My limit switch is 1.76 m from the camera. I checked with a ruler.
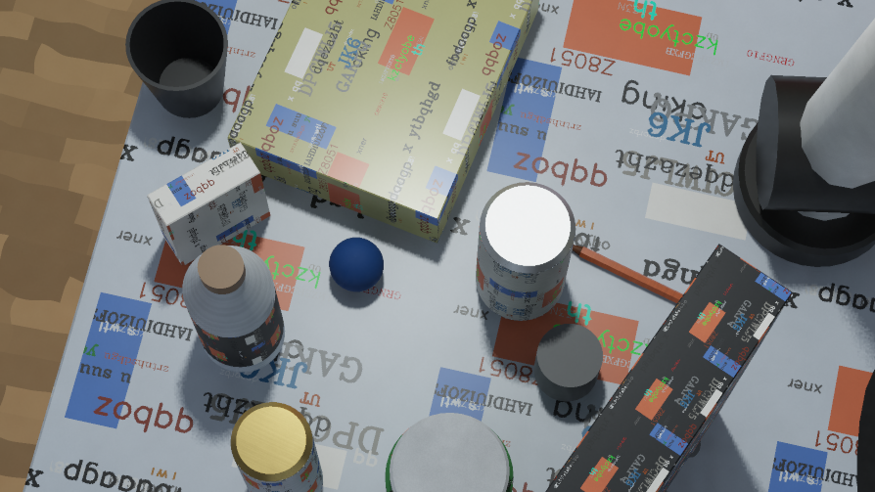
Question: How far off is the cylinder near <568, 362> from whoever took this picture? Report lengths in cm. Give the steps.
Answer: Physical span: about 4.7 cm
Edges: (536, 354), (599, 370)
Span in pixels = sqrt((599 - 536)^2 + (370 - 354)^2) = 65 px
Focal length: about 1910 px
Depth = focal length * physical span / span in pixels = 1910 * 4.7 / 65 = 138.1 cm
